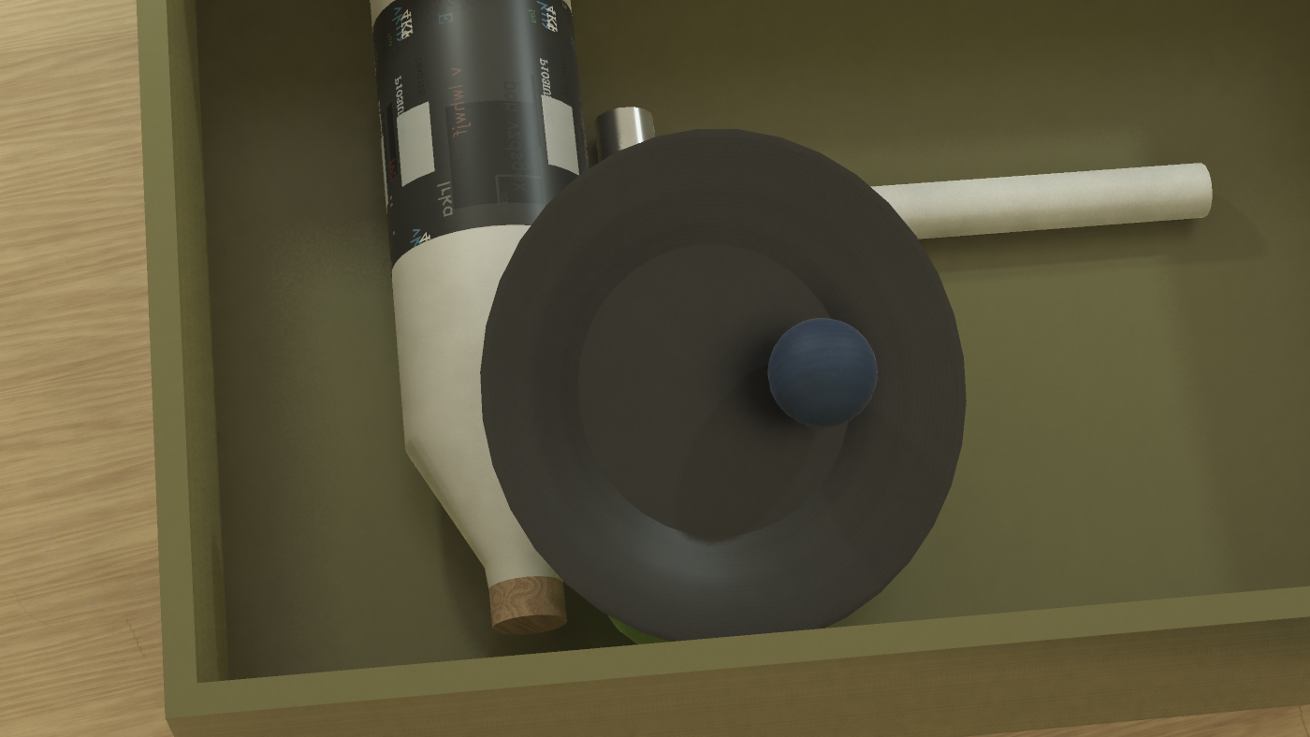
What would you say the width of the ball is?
4.2 centimeters.
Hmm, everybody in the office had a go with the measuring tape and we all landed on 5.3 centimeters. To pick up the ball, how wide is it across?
5.3 centimeters.
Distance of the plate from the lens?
116.4 centimeters.
